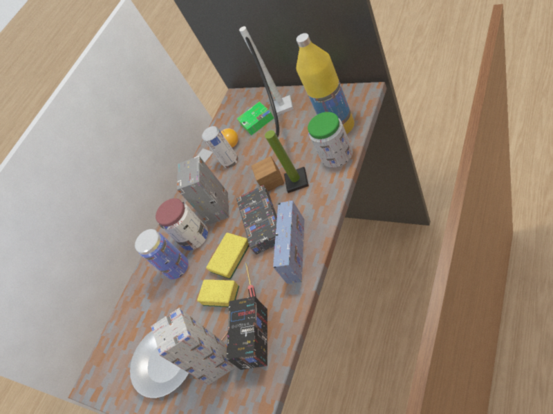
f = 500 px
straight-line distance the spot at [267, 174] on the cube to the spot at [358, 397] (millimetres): 935
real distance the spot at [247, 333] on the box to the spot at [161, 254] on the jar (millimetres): 320
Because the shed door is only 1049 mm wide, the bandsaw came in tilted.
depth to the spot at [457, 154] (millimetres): 2195
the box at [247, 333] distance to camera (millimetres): 1071
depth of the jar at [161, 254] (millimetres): 1242
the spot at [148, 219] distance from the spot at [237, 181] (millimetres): 405
